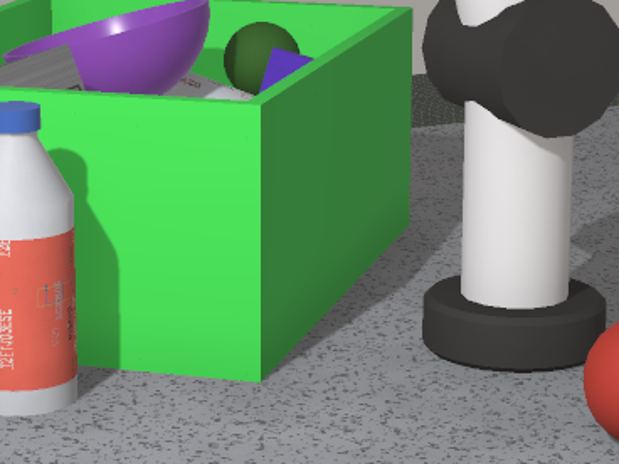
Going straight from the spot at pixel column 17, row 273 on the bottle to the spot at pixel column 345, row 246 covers 33 cm.
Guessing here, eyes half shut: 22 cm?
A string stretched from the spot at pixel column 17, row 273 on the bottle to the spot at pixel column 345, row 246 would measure 33 cm.
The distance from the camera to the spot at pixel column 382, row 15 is 164 cm.
